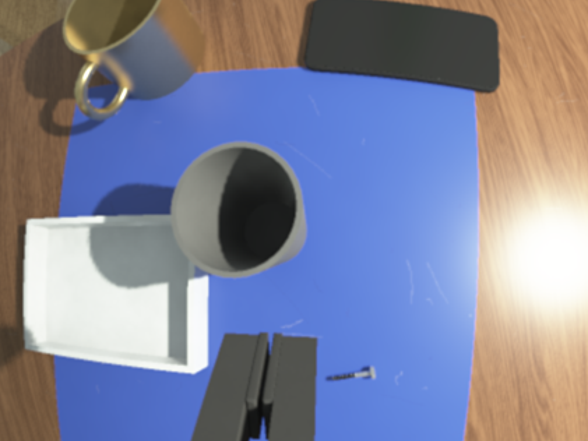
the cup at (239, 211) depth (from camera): 29cm
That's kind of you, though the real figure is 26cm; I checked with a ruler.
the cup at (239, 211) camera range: 26cm
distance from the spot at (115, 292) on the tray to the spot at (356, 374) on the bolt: 18cm
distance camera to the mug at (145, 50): 25cm
